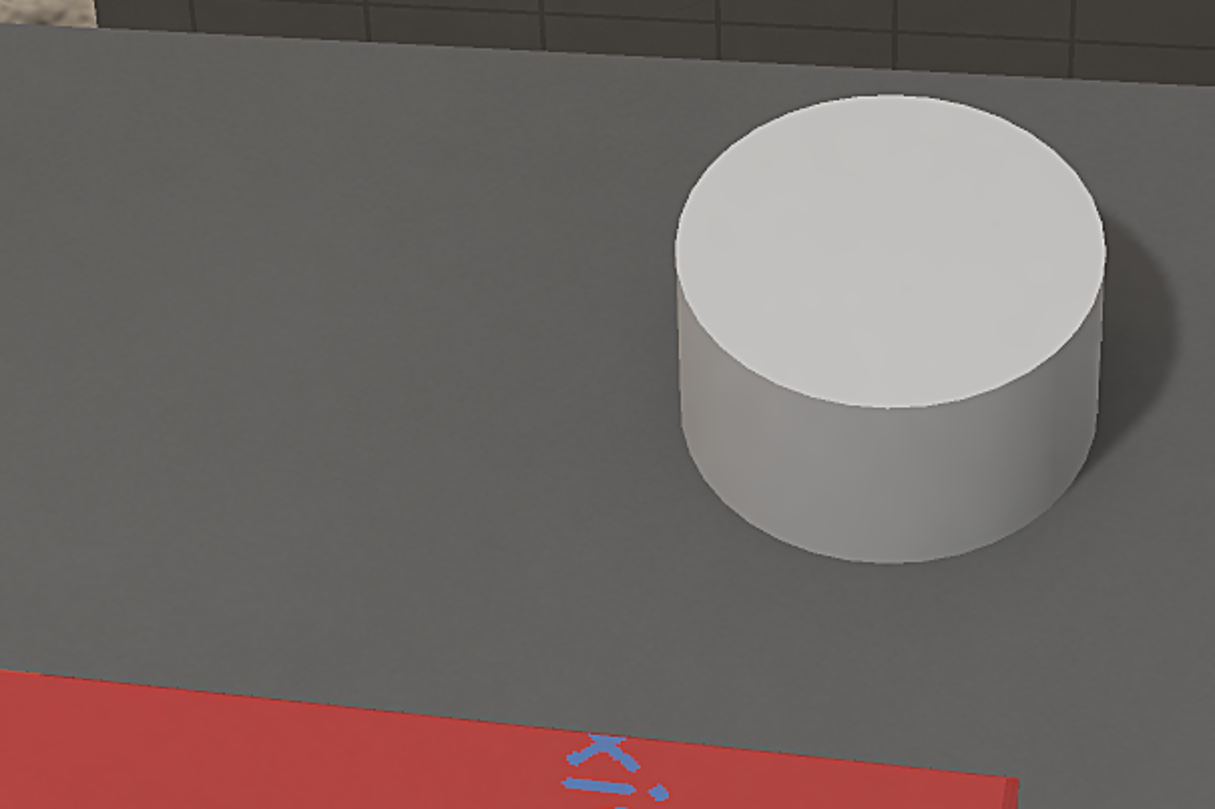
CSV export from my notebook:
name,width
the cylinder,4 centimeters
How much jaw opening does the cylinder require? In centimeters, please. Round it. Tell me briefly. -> 4 centimeters
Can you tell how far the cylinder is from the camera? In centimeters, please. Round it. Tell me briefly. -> 52 centimeters from the camera.
